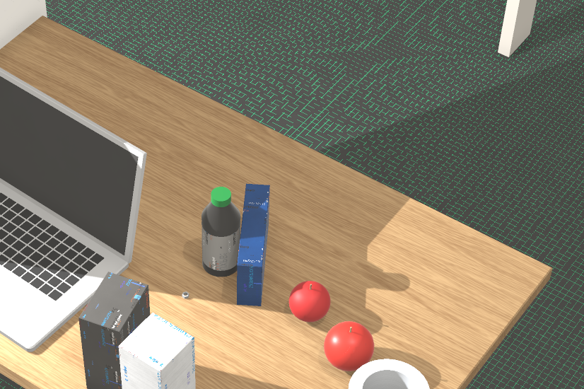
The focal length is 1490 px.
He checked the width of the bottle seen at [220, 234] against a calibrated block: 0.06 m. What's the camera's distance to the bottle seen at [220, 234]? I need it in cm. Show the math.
True size = 6.0 cm (from the question)
Edge pixels: (201, 231), (240, 231)
Size in the image = 240 - 201 = 39 px
Distance = focal length × true size / size in the image = 1490 × 6.0 / 39 = 229.2 cm
